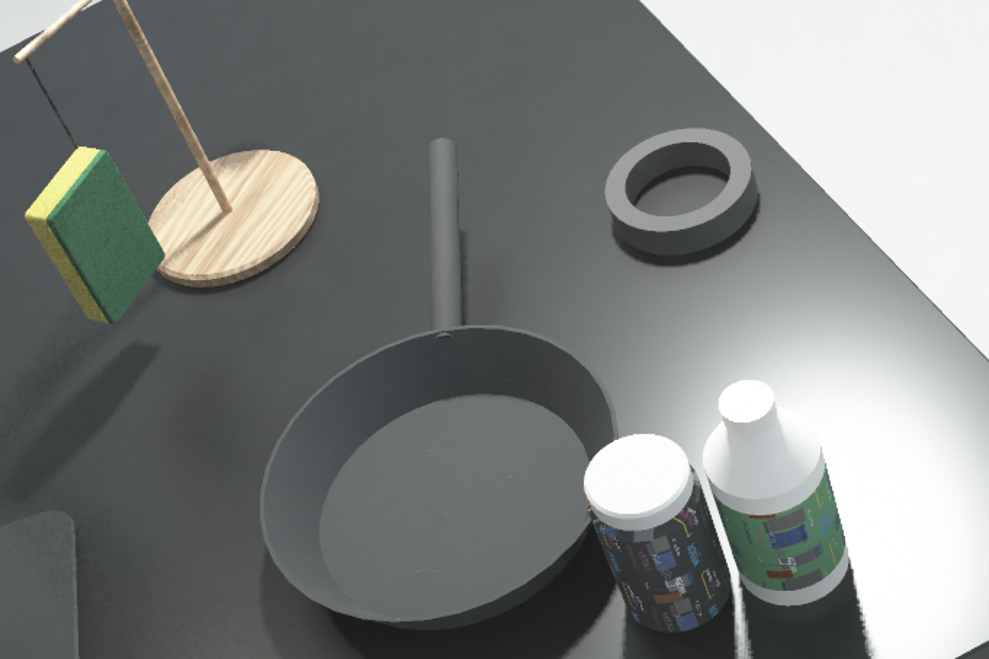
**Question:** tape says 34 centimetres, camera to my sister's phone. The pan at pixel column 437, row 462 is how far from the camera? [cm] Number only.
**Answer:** 130.4

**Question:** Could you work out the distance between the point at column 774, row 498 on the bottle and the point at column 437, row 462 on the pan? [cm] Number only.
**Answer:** 29

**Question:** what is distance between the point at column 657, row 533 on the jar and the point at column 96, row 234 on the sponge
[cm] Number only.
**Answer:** 49.6

